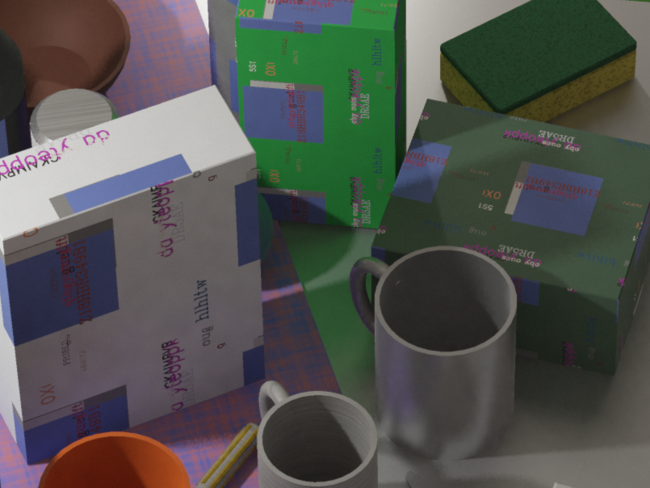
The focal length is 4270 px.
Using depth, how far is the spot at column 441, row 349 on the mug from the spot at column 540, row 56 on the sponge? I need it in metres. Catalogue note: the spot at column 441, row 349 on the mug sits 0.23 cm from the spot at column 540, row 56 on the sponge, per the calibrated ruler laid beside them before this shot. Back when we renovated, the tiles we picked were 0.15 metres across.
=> About 0.23 metres, going by the photo. Is 0.23 cm a typo?
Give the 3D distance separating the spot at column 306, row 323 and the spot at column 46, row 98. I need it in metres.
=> 0.21 metres
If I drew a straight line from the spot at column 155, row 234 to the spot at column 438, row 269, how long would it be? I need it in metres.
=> 0.19 metres
